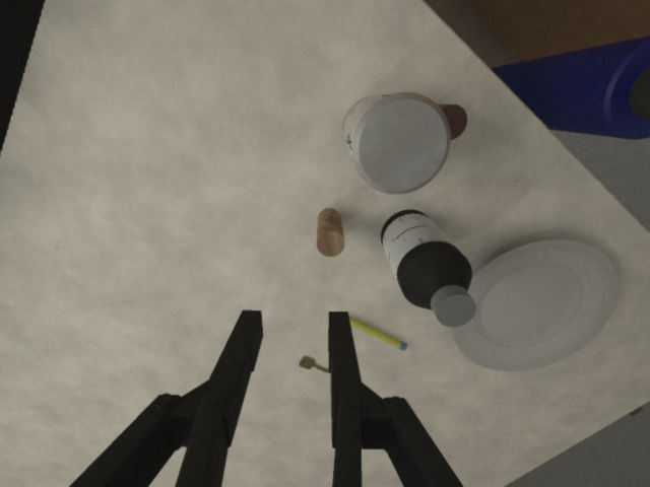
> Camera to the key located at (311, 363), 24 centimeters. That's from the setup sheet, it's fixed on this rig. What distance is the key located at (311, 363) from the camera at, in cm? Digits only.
24
